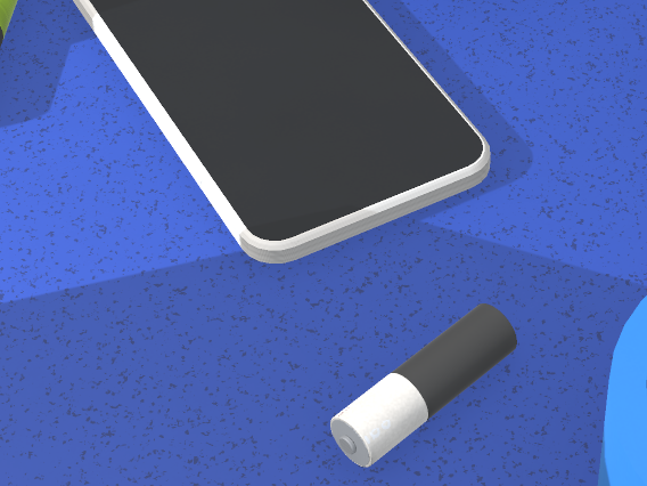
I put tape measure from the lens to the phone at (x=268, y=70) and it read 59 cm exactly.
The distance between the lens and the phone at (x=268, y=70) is 59 cm.
